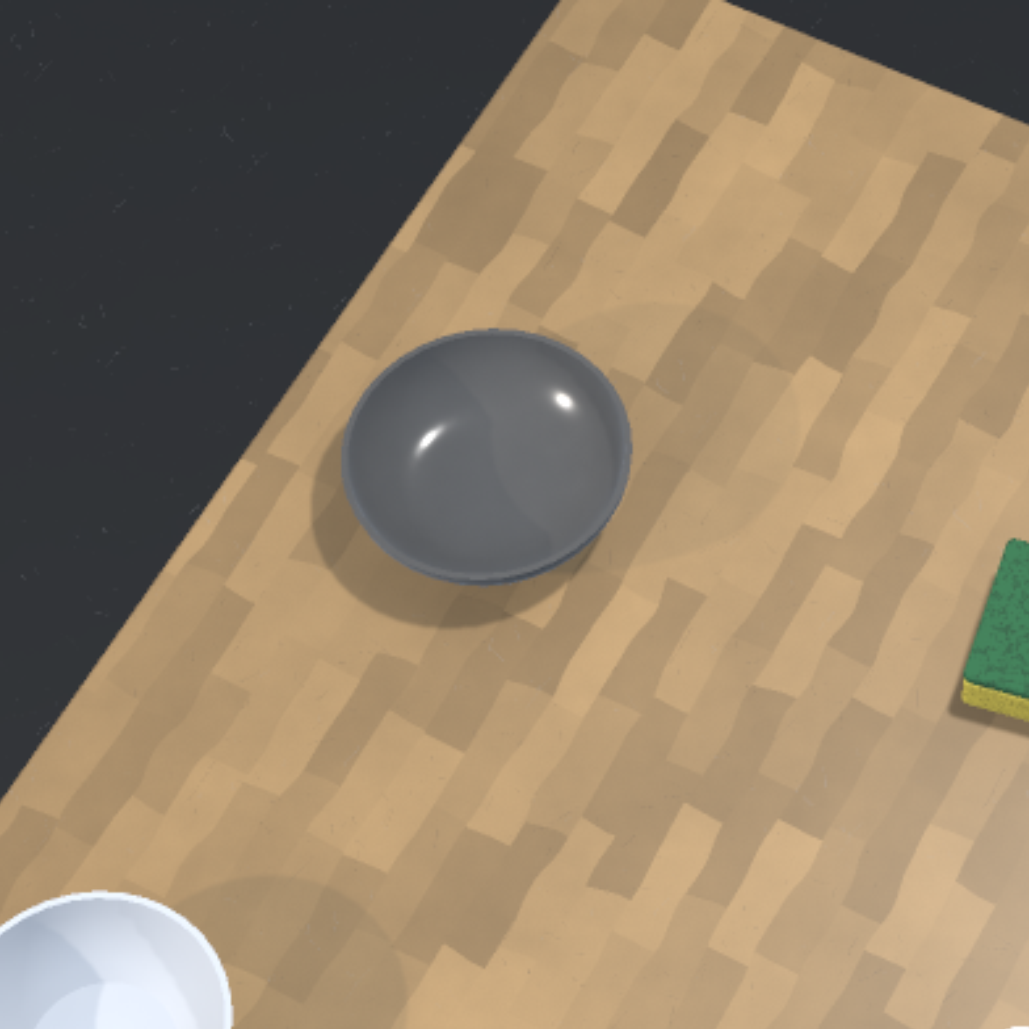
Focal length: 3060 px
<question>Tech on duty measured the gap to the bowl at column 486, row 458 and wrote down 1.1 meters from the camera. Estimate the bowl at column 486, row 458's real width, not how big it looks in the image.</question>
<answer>0.1 meters.</answer>
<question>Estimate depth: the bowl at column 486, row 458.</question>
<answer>1.1 meters.</answer>
